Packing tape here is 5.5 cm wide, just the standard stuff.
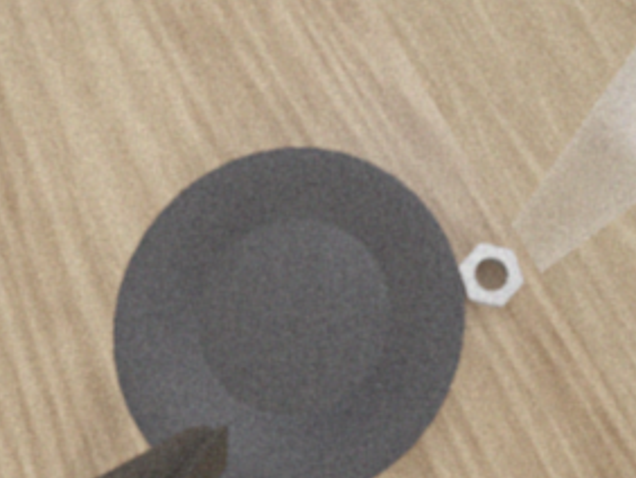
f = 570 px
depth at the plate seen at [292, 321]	34 cm
